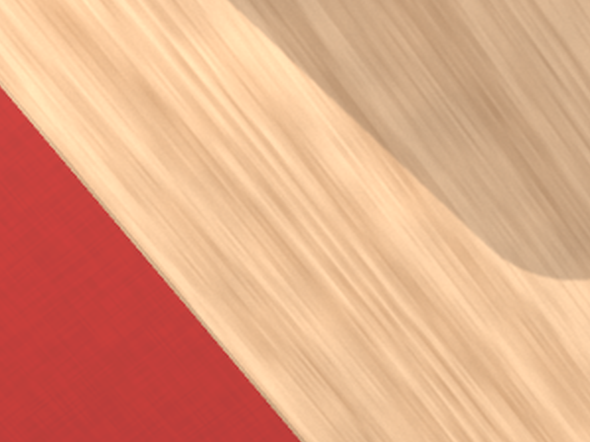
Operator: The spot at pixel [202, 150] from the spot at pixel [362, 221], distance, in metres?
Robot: 0.057 m or so.
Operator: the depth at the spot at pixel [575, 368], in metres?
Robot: 0.368 m, roughly.
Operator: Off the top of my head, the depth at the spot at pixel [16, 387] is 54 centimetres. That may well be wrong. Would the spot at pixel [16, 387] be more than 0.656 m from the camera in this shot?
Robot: Yep.
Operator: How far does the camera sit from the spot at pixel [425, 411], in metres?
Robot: The depth is 0.373 m.
